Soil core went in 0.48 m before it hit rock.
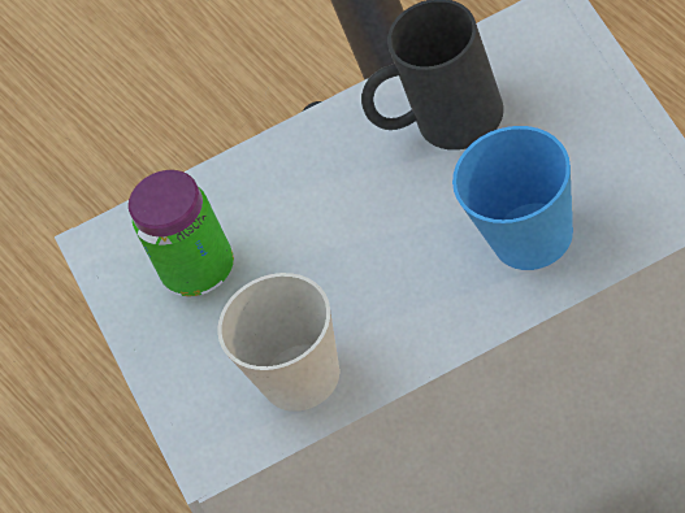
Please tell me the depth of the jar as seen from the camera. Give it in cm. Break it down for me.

Actual span ≈ 10.5 cm
Edge pixels: (151, 174), (208, 289)
Span in the image = √((208 - 151)² + (289 - 174)²) = 128 px
Focal length ≈ 3040 px
Depth = focal length × actual span / span in the image = 3040 × 10.5 / 128 = 249.4 cm
